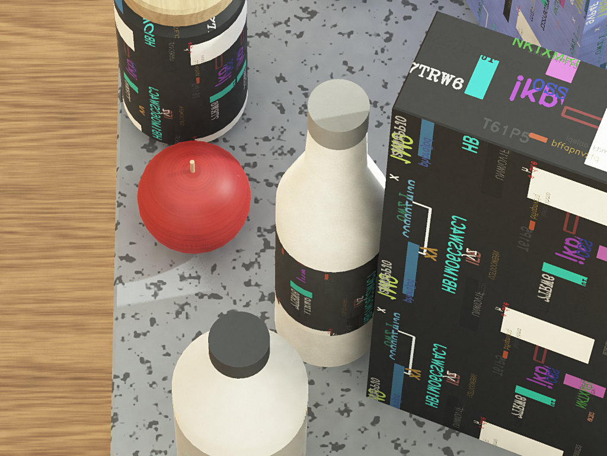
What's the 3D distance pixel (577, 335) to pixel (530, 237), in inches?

3.3 inches.

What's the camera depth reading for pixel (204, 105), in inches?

53.3 inches.

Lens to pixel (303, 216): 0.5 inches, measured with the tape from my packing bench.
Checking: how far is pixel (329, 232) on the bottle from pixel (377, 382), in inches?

5.2 inches.

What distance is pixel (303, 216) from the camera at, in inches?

It looks closer to 47.2 inches, so I'd double-check that 0.5 inches.

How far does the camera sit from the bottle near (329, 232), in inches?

47.2 inches.

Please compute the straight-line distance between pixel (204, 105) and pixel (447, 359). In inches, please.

8.8 inches.

